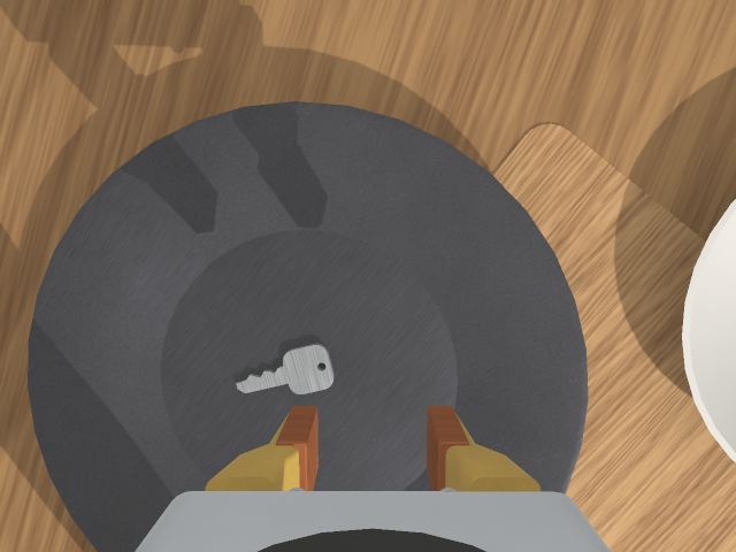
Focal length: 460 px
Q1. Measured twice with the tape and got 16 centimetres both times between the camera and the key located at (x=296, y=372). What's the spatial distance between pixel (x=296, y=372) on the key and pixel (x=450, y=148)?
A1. It comes to 9.1 centimetres.

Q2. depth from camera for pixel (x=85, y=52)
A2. It's 15.9 centimetres away.

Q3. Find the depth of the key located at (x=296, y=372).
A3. The camera is 16 centimetres from the key located at (x=296, y=372).

